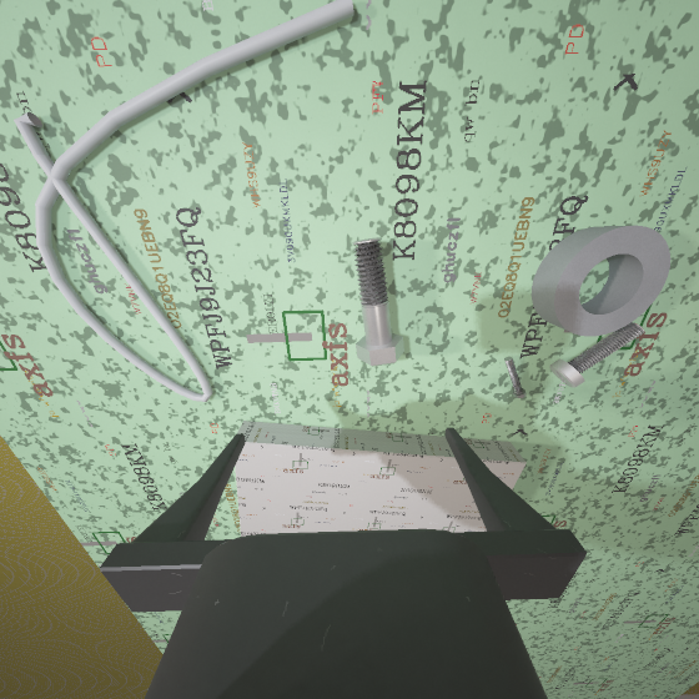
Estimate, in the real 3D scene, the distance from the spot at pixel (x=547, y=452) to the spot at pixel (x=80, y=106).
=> 35.8 cm.
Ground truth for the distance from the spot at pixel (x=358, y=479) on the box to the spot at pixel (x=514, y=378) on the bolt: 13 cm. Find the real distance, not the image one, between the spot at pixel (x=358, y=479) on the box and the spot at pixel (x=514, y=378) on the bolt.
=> 13 cm.
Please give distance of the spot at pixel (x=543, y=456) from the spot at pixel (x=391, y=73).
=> 27.2 cm.
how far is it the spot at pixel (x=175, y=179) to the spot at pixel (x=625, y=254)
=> 23.2 cm.
